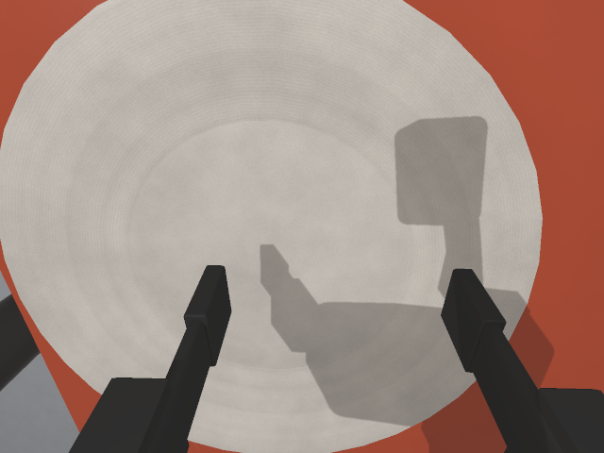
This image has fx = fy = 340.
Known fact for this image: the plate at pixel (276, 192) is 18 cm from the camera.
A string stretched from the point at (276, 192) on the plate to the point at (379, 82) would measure 7.2 cm.
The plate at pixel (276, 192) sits 18 cm from the camera.
